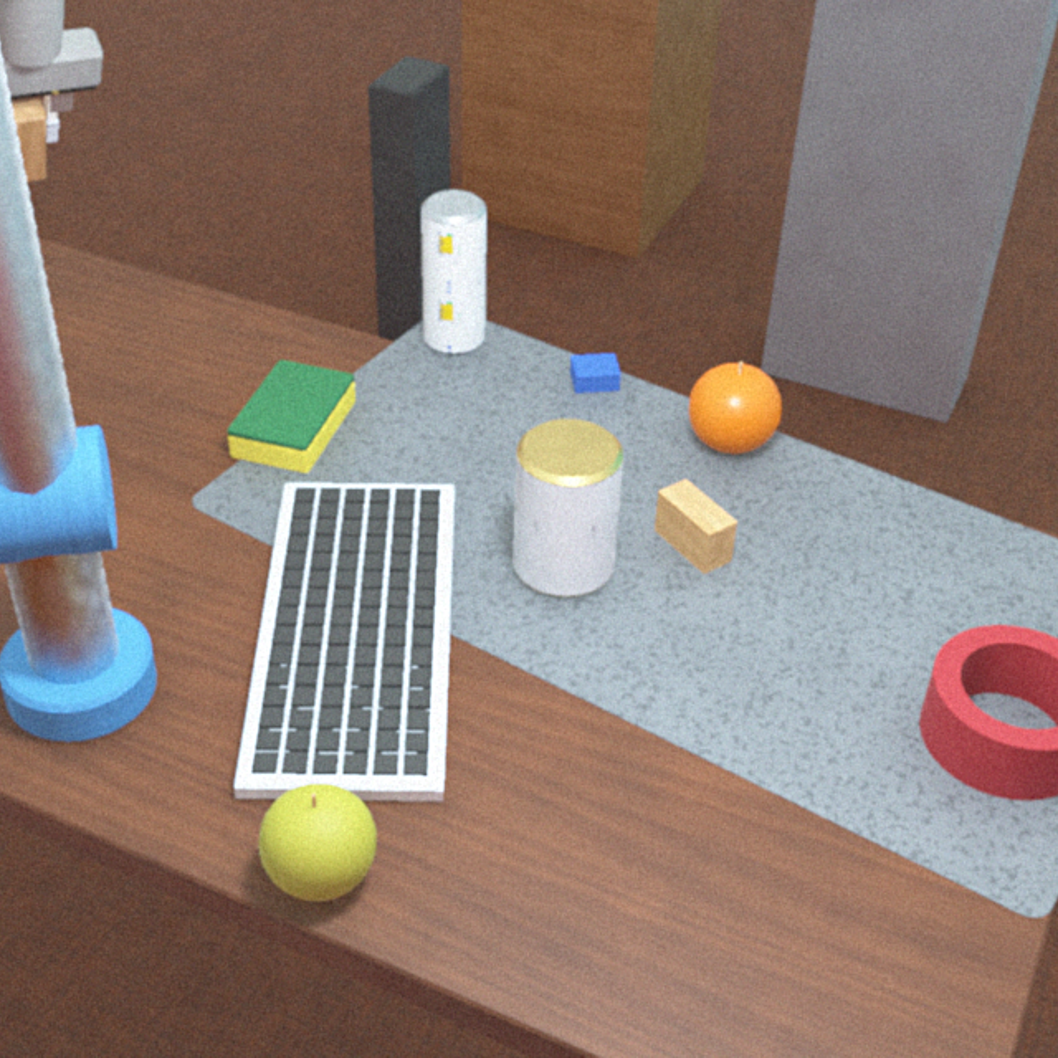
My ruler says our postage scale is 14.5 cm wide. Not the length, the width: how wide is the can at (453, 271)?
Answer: 5.1 cm.
